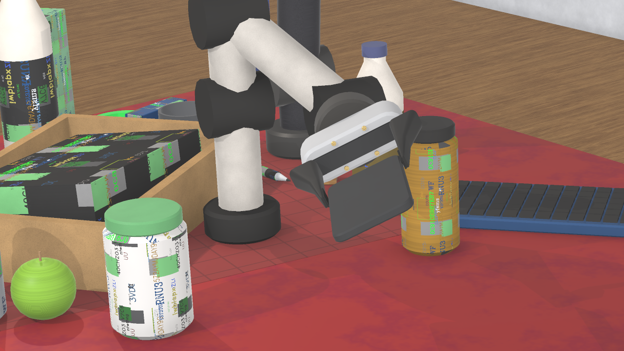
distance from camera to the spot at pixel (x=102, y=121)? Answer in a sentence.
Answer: The spot at pixel (x=102, y=121) is at a depth of 210 cm.
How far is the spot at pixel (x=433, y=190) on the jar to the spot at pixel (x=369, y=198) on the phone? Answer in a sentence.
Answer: A string stretched from the spot at pixel (x=433, y=190) on the jar to the spot at pixel (x=369, y=198) on the phone would measure 34 cm.
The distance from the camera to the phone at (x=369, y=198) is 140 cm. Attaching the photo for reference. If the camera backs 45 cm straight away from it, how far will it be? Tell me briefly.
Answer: That comes to 185 cm.
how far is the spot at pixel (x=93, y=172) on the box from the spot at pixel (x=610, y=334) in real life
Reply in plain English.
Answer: Straight-line distance, the spot at pixel (x=93, y=172) on the box to the spot at pixel (x=610, y=334): 59 cm.
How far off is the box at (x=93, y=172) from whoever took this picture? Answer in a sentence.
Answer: Along the camera's viewing axis, the box at (x=93, y=172) is 176 cm out.
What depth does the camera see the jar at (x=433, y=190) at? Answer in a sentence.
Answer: Along the camera's viewing axis, the jar at (x=433, y=190) is 172 cm out.
